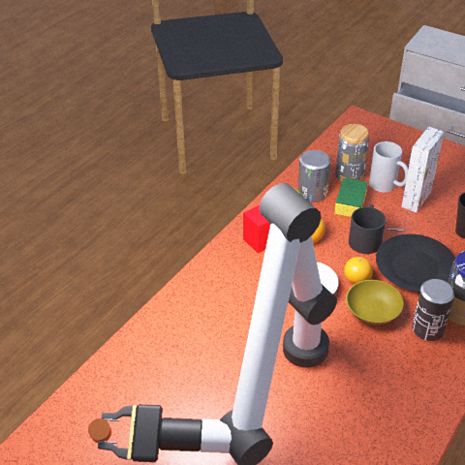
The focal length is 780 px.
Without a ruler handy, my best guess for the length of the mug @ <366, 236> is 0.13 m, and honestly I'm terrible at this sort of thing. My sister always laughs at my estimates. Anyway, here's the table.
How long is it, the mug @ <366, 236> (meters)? 0.11 m.
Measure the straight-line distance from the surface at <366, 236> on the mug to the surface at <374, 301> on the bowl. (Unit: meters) 0.16 m.
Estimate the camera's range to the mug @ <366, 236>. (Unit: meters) 1.73 m.
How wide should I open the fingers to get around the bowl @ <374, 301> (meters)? 0.12 m.
